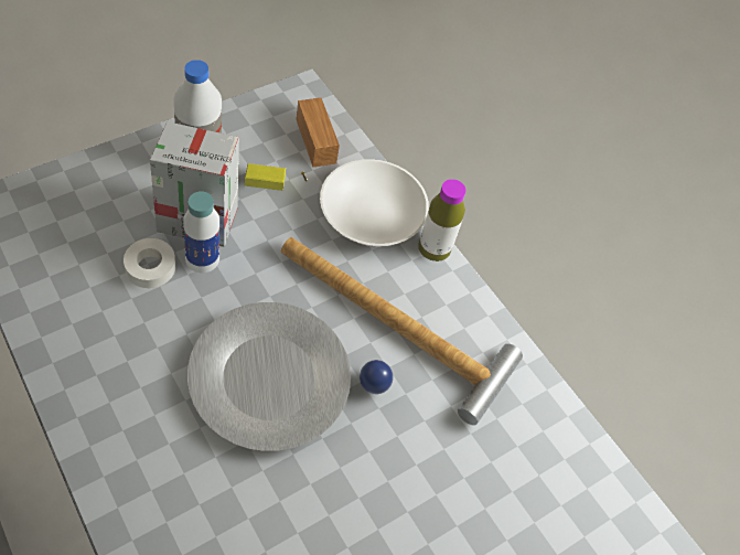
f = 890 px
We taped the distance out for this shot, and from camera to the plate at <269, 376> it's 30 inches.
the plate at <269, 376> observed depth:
30 inches
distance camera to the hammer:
30.8 inches
